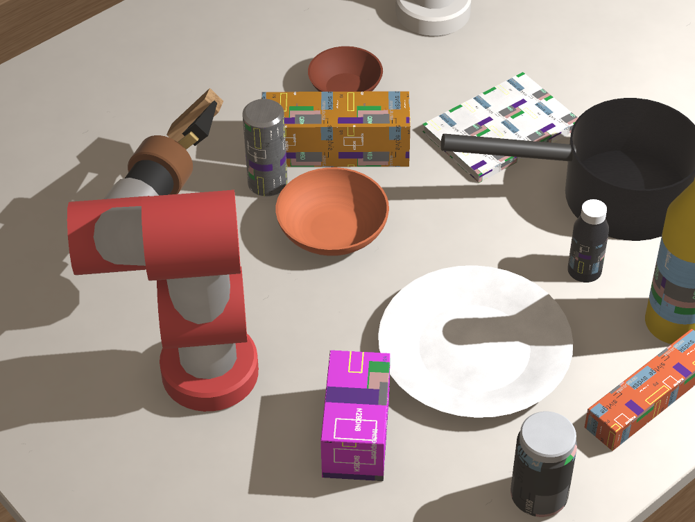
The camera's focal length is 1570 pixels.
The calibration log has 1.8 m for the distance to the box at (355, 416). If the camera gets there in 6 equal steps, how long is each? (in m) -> 0.3 m
